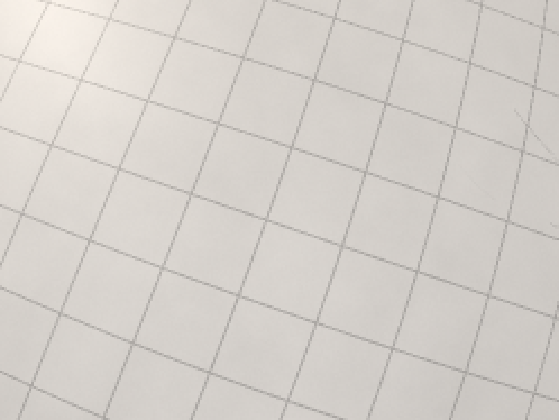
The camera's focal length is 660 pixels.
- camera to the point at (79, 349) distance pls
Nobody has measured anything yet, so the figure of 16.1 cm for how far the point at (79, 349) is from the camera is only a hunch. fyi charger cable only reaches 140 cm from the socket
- about 18.5 cm
